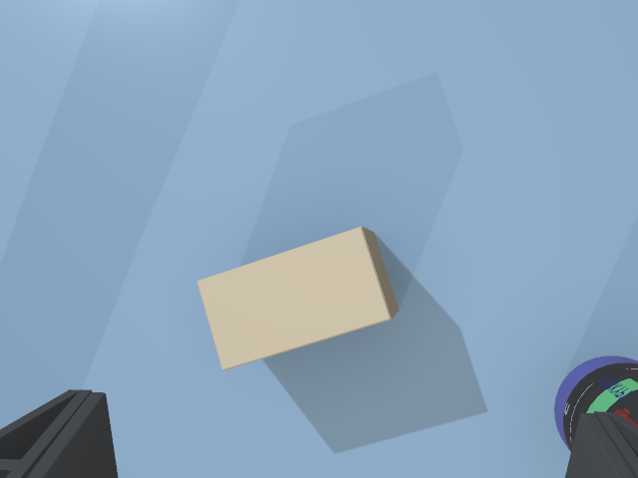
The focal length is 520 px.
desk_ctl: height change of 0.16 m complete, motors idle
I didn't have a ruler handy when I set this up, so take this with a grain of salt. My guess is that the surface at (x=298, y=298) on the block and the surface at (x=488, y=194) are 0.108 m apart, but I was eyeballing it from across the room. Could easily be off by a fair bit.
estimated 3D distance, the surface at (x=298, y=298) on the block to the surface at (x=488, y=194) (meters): 0.089
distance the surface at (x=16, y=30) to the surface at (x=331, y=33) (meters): 0.155
